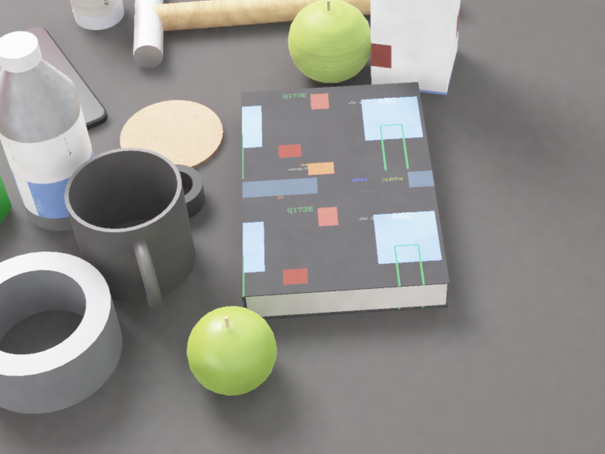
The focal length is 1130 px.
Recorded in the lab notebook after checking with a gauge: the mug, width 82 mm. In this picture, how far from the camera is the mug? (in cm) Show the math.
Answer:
Real span = 8.2 cm (from the question)
Edge pixels: (77, 241), (189, 218)
Span in the image = √((189 − 77)² + (241 − 218)²) = 114 px
Depth = focal length × real span / span in the image = 1130 × 8.2 / 114 = 81.3 cm
